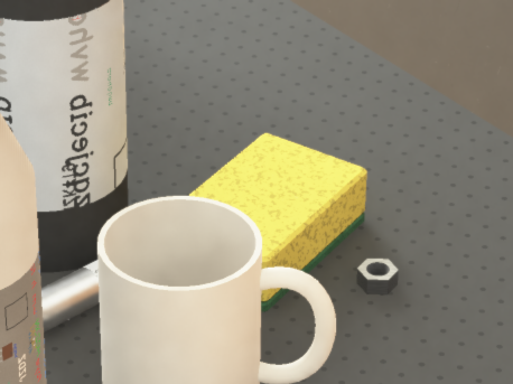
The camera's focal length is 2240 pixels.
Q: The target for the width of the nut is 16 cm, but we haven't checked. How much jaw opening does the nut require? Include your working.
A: Depth ~ 120.0 cm
Opposite edges: (357, 276), (397, 276)
Span in the image = 397 - 357 = 40 px
Real span = depth * span in the image / focal length = 120.0 * 40 / 2240 = 2.1 cm
